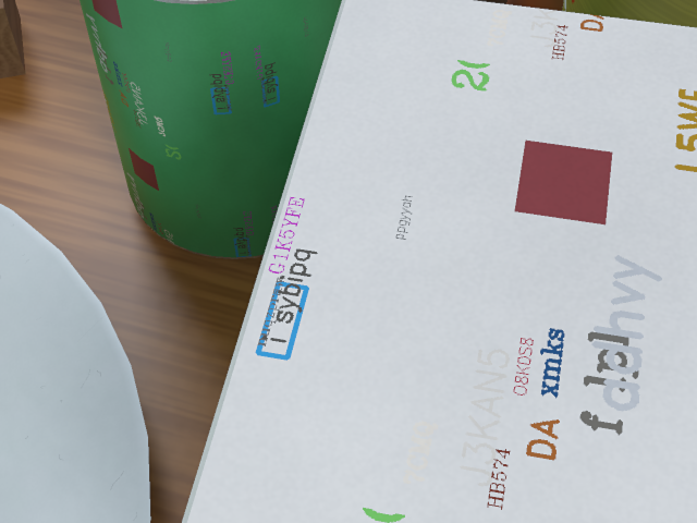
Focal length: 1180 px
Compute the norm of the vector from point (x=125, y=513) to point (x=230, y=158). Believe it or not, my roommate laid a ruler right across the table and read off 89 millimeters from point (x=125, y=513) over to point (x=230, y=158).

No need to estimate: it's 89 millimeters.

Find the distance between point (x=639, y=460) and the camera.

The camera is 124 millimeters from point (x=639, y=460).

